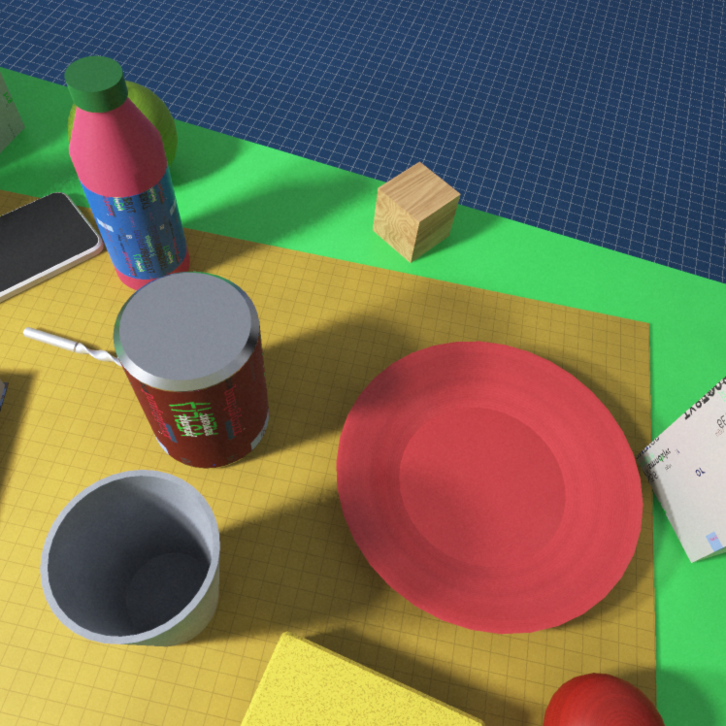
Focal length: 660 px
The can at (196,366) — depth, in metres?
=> Approx. 0.325 m
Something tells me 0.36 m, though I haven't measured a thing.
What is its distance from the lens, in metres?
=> Approx. 0.325 m
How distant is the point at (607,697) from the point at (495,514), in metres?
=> Approx. 0.119 m
